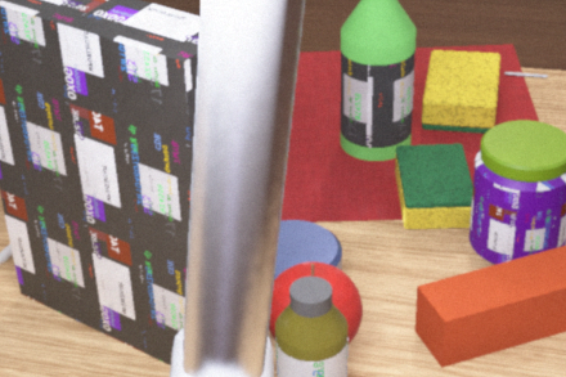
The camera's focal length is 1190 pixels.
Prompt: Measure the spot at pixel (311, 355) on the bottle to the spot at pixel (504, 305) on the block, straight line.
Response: About 6.7 inches.

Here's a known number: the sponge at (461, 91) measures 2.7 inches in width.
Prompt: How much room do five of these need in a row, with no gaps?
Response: 13.5 inches.

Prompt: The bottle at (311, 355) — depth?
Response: About 32.7 inches.

